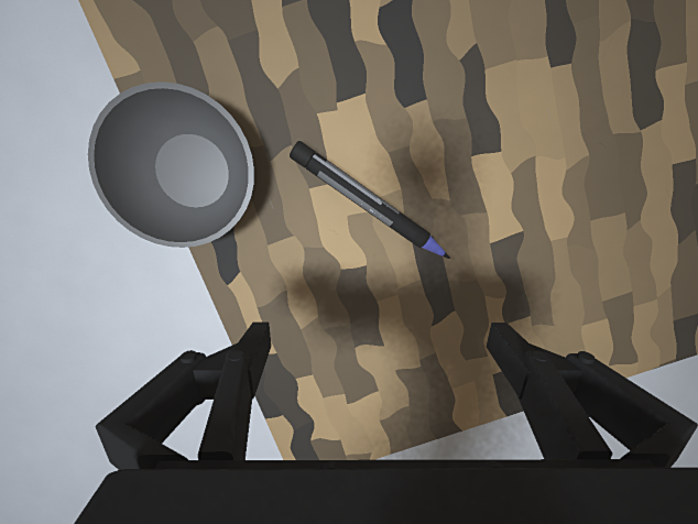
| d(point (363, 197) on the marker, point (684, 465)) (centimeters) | 38.7 |
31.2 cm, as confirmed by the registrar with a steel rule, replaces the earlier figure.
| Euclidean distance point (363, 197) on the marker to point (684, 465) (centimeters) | 31.2 |
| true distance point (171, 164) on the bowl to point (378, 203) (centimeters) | 10.5 |
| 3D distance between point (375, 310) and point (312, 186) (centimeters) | 8 |
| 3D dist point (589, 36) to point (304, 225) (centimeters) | 17.5 |
